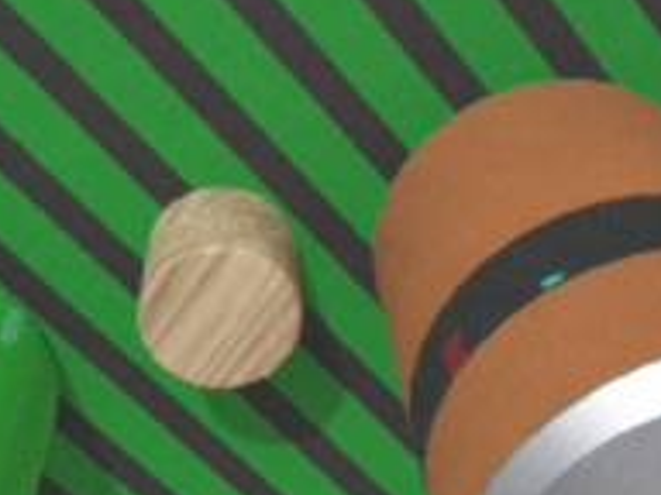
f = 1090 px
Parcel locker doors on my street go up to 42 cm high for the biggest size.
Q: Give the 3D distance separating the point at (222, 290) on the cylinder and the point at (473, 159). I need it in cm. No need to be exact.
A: 5 cm.
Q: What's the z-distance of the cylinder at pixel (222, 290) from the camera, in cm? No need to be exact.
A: 21 cm.
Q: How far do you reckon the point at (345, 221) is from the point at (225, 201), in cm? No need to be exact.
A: 3 cm.
